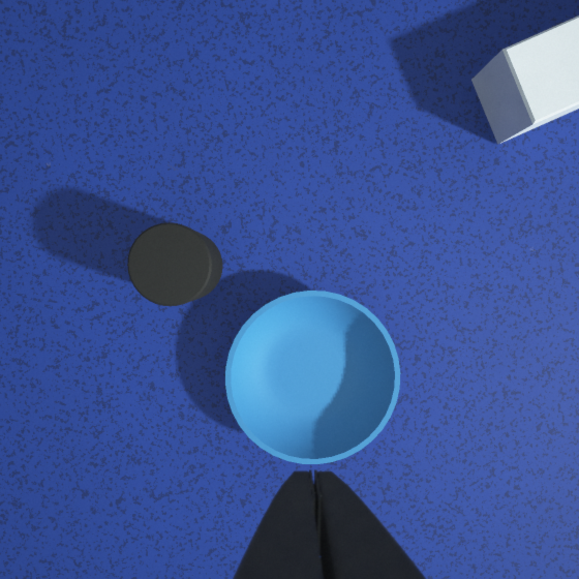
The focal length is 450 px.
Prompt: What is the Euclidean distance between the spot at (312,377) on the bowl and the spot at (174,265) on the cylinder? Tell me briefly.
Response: Roughly 10.5 cm.

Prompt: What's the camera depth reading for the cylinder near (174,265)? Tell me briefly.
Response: It's roughly 21.5 cm from the lens.

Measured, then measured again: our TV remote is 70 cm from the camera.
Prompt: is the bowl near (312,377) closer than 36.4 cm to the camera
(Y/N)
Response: Y.

